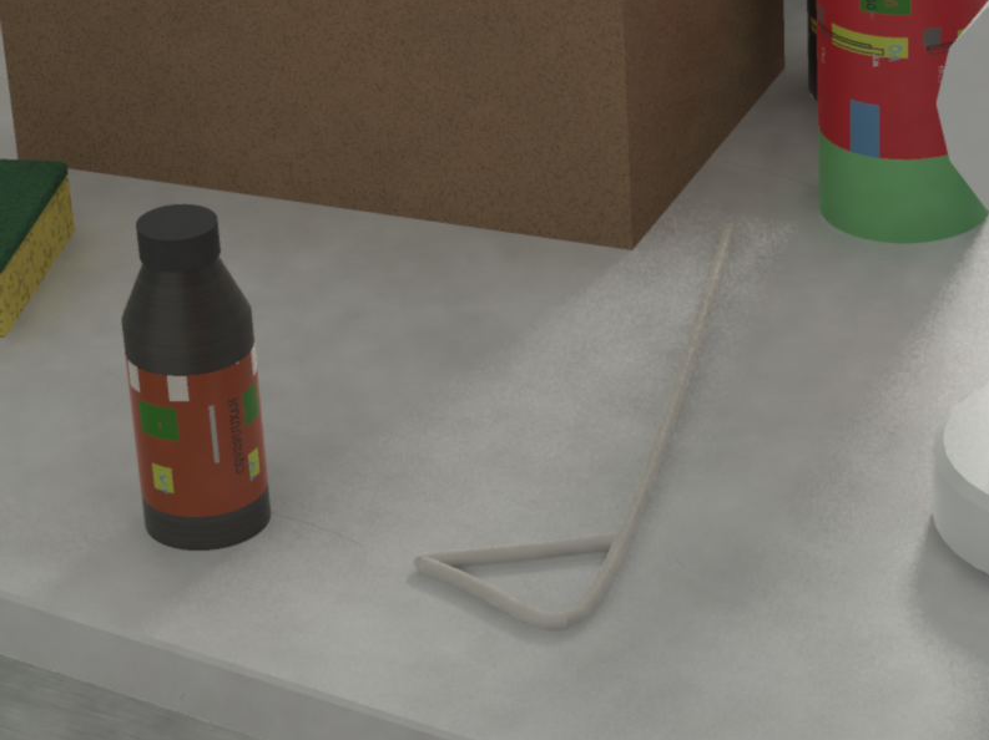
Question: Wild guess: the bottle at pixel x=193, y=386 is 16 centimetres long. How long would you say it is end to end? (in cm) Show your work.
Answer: Depth ≈ 147.5 cm
Edges: (174, 204), (211, 550)
Size in pixels = √((211 − 174)² + (550 − 204)²) = 348 px
Focal length ≈ 3940 px
True size = depth × size in pixels / focal length = 147.5 × 348 / 3940 = 13.0 cm
